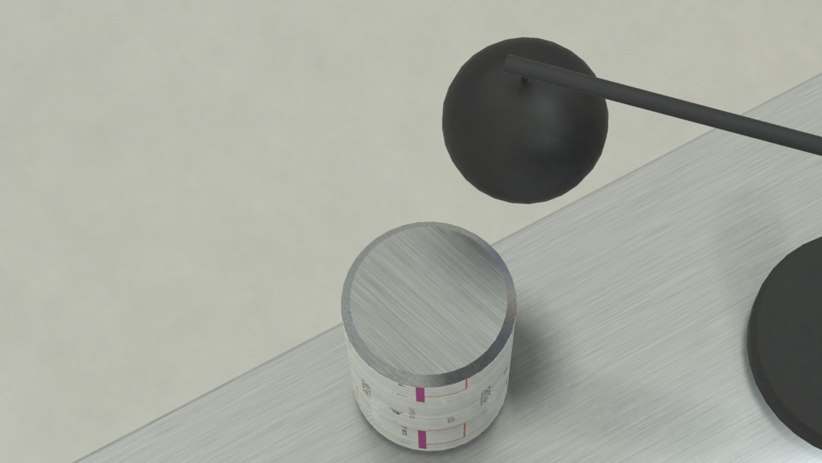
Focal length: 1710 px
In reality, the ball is 6 cm wide.
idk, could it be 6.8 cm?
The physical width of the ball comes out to 6 cm.
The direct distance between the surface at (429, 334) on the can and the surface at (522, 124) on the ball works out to 10.4 cm.
